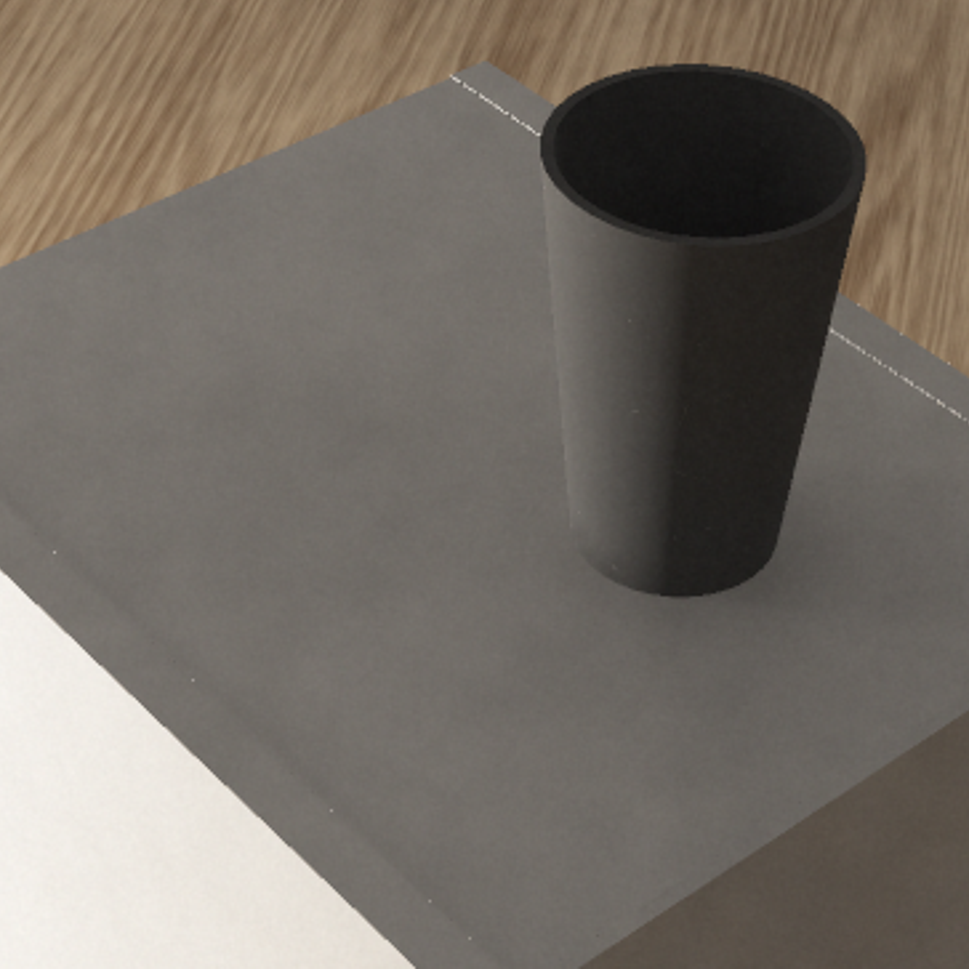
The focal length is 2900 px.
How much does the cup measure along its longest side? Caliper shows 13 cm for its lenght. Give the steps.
True span = 13.0 cm, as given
Answer: 13.0 cm
